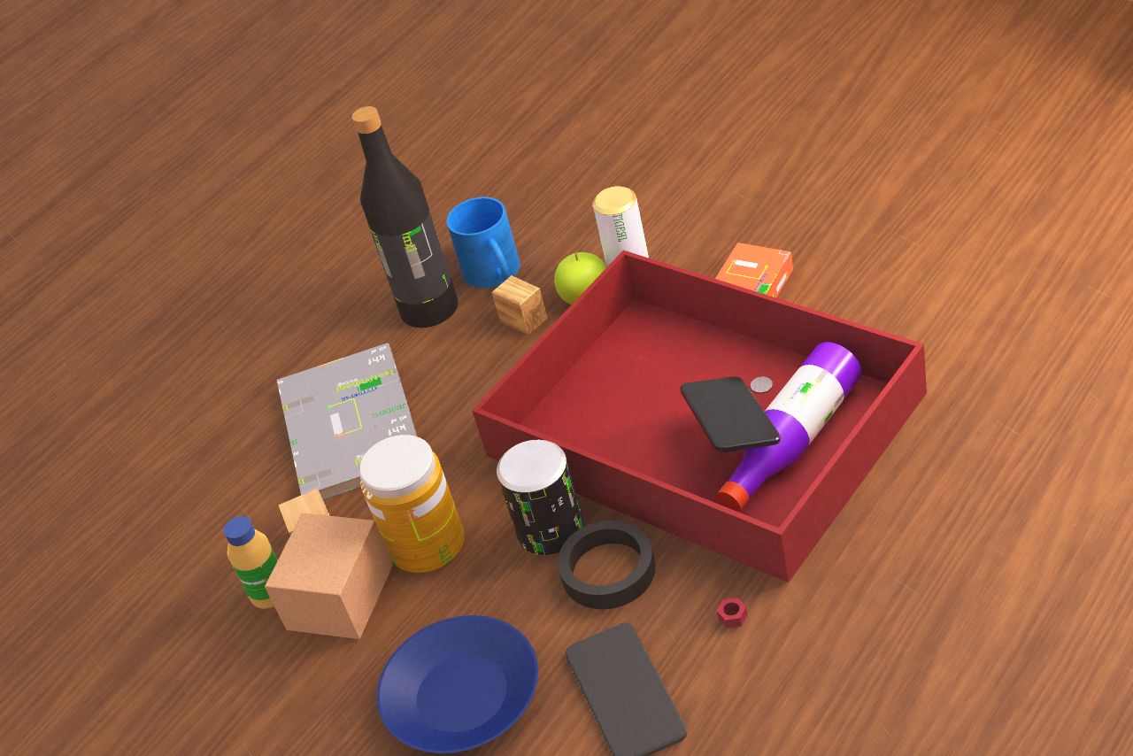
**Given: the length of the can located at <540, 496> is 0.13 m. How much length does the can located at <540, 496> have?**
0.13 m

